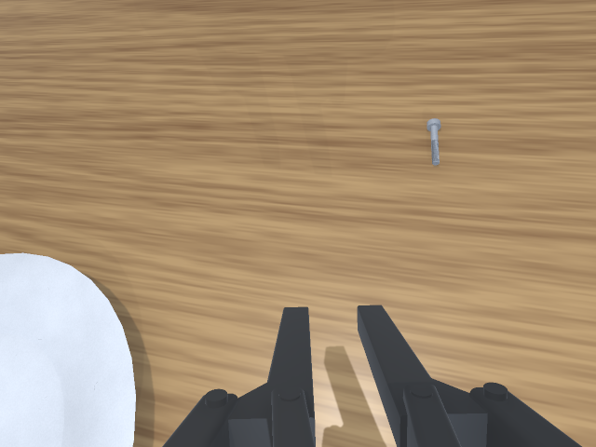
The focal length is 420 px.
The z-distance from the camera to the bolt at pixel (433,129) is 23.7 cm.
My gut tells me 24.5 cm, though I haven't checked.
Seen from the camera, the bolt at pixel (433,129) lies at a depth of 23.7 cm.
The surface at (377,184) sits 23.4 cm from the camera.
